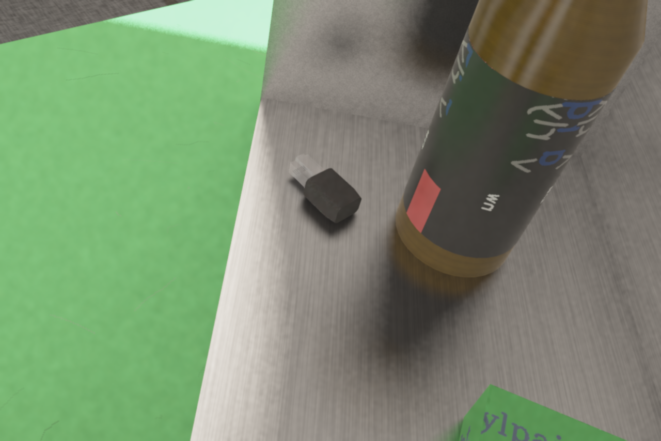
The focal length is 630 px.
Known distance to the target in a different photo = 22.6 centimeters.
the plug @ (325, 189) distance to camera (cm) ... 30.1
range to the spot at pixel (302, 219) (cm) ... 30.3
